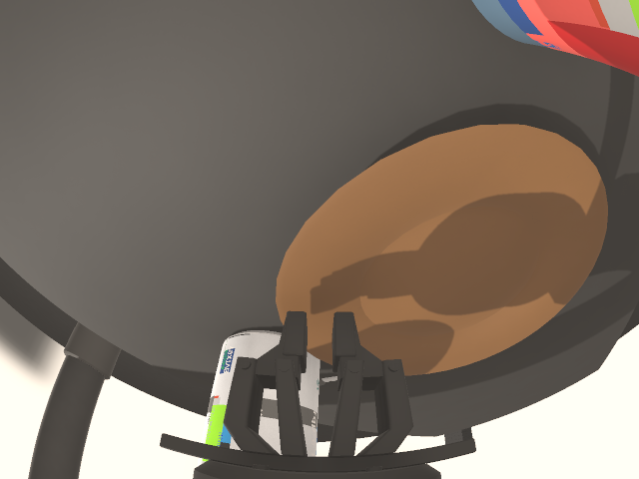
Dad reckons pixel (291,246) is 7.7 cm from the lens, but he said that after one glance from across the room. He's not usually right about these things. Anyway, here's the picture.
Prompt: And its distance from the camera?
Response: It's about 9.8 cm away.

